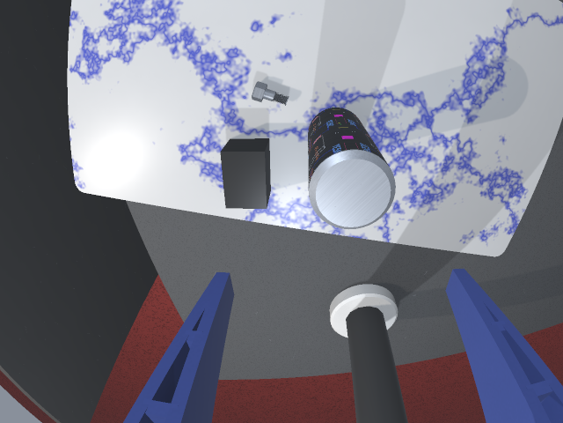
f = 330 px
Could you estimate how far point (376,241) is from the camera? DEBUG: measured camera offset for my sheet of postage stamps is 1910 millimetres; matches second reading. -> 362 millimetres
